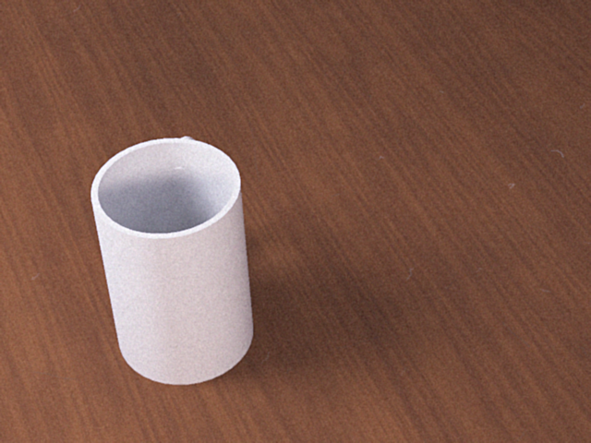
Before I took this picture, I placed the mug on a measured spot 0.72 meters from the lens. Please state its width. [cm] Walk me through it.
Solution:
Distance from the camera ~ 72.0 cm (given)
Opposite edges: (107, 273), (246, 249)
Size in the image = sqrt((246 - 107)**2 + (273 - 249)**2) = 141 px
Focal length ~ 1380 px
Physical size = distance from the camera * size in the image / focal length = 72.0 * 141 / 1380 = 7.4 cm
